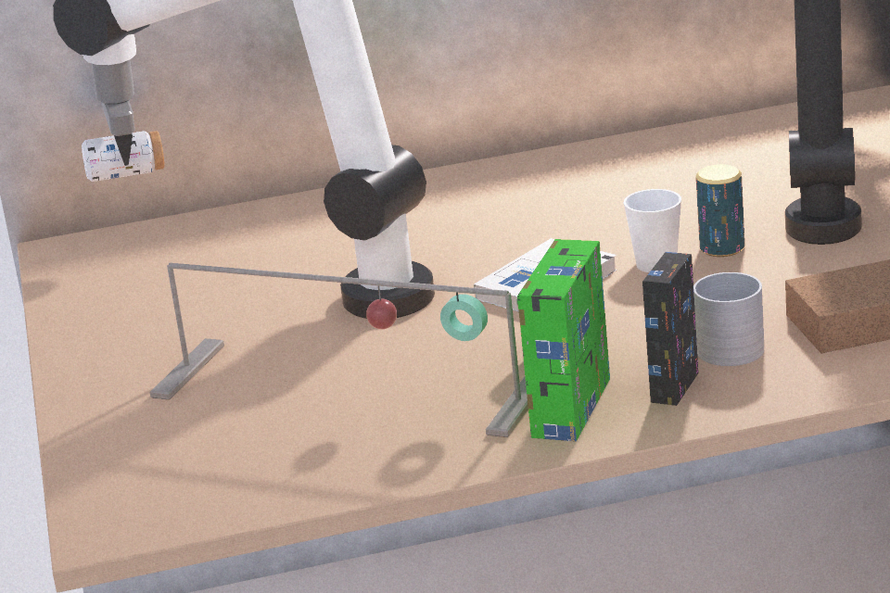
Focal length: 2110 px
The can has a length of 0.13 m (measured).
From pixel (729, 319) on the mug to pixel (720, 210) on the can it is 0.33 m.
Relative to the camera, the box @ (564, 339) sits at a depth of 2.52 m.
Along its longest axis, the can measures 0.13 m.
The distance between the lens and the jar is 3.11 m.
